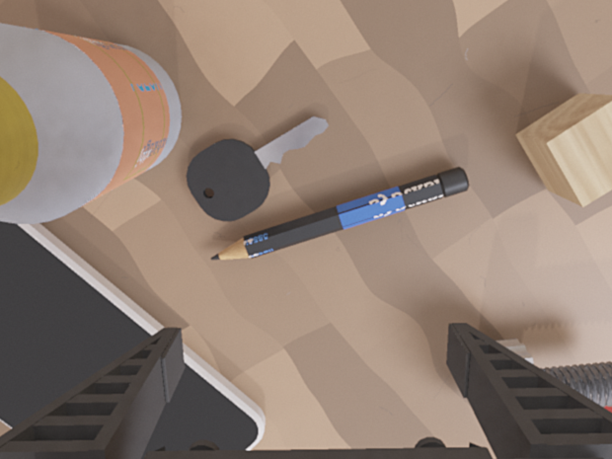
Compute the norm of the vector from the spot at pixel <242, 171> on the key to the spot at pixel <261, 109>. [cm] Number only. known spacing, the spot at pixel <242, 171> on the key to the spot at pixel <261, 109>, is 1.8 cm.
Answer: 1.8
